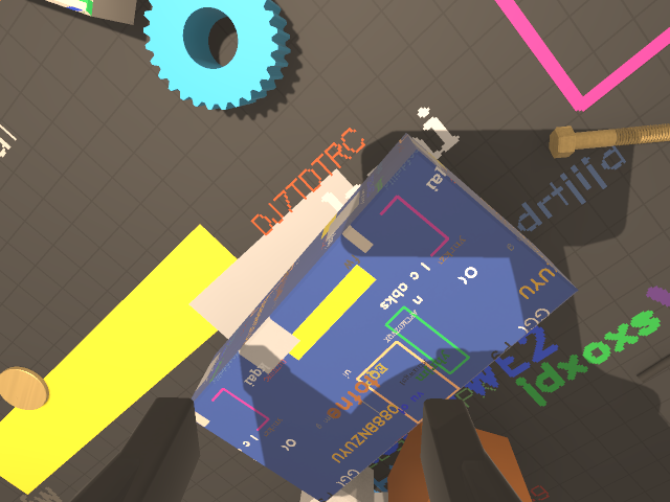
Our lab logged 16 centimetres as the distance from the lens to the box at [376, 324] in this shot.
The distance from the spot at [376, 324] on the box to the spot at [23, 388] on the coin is 20 centimetres.
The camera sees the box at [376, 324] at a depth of 16 centimetres.
